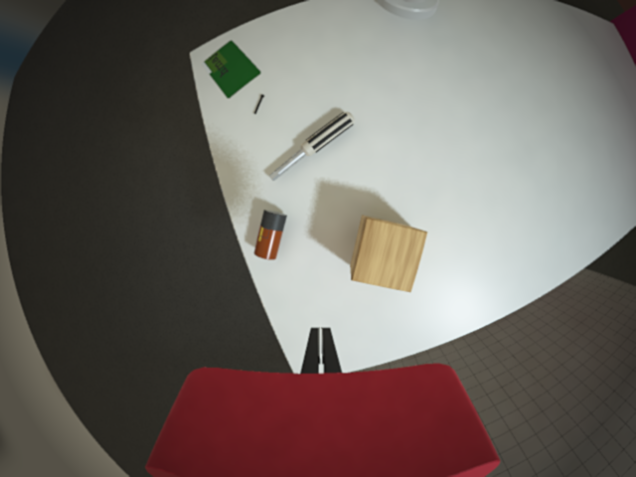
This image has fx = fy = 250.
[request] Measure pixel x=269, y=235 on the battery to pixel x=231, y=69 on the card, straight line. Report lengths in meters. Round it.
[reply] 0.23
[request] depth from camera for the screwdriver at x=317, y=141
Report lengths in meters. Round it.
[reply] 0.25
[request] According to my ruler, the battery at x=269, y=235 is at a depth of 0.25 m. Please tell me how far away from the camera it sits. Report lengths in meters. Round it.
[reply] 0.25
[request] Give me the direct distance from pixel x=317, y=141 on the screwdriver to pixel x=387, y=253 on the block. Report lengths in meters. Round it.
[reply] 0.13
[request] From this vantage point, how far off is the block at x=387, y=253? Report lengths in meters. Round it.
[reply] 0.21
